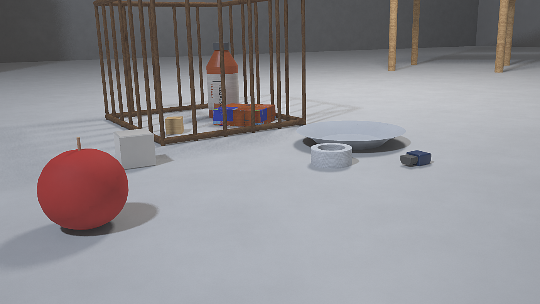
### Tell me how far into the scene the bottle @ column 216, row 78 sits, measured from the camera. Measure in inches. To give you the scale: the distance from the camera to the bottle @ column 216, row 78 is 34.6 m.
34.6 m can't be right. It looks like about 34.6 inches.

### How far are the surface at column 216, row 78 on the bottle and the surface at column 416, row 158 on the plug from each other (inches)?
It comes to 17.6 inches.

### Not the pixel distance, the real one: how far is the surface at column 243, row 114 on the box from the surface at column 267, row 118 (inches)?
approx 1.7 inches

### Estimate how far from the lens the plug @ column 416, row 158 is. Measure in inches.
Looks like 21.4 inches.

